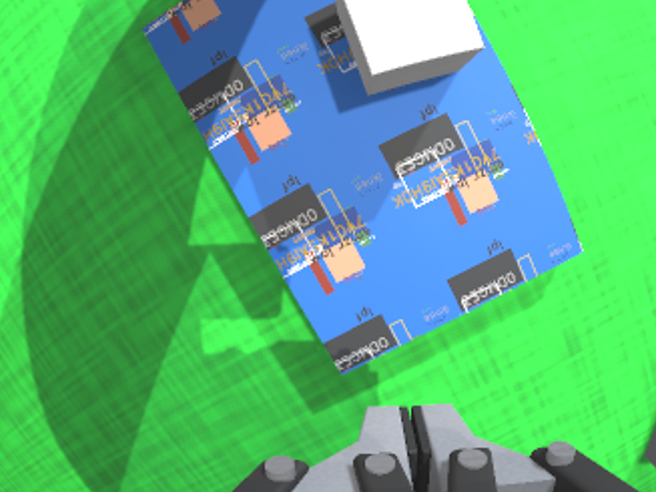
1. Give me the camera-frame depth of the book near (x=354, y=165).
18cm, roughly.
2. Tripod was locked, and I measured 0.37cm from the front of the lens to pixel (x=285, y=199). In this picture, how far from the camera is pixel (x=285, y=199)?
0.37cm can't be right. It looks like about 18cm.
